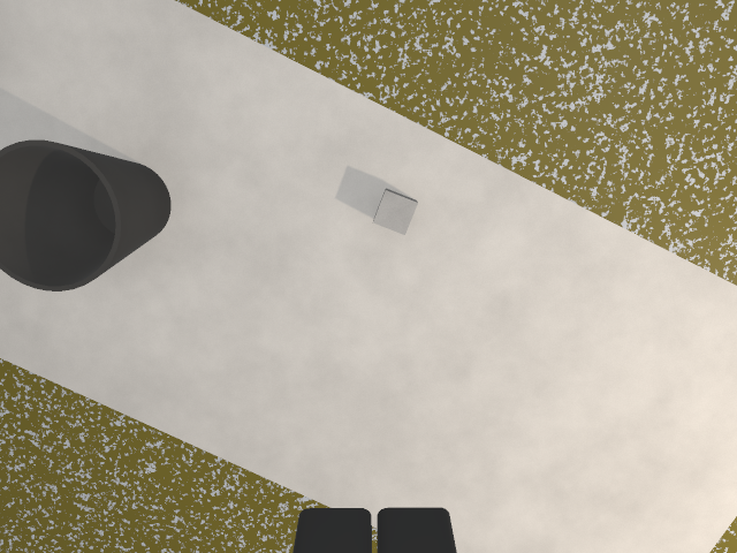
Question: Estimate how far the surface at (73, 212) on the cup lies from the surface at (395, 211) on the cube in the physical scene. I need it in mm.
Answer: About 224 mm

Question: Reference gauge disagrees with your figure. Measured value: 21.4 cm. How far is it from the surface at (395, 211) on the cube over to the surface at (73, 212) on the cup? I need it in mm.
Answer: 214 mm

